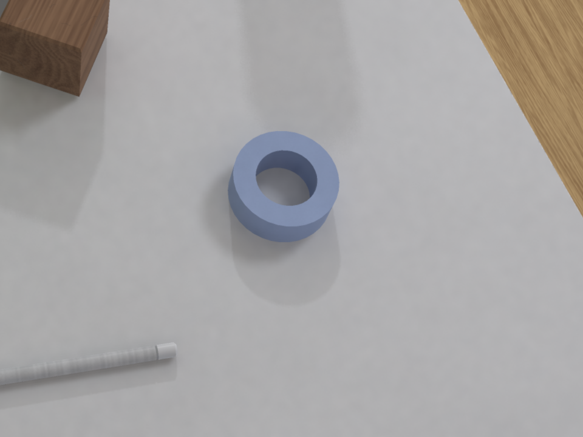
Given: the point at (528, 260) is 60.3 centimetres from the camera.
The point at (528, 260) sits 60.3 centimetres from the camera.
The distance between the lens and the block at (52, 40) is 55.5 centimetres.
